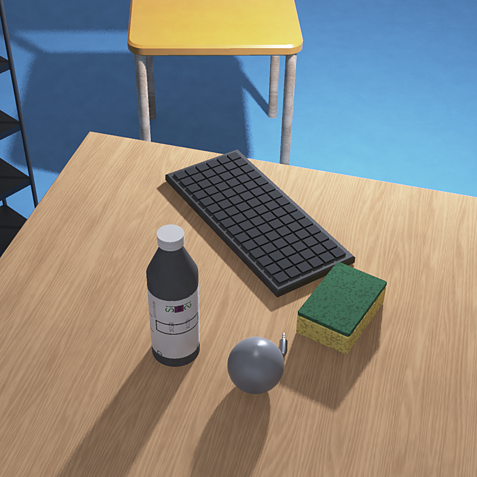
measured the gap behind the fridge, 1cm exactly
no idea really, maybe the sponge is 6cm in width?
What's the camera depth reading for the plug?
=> Estimated at 108cm.
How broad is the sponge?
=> 8cm, roughly.
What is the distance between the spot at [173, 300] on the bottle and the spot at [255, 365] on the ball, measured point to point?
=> roughly 12cm
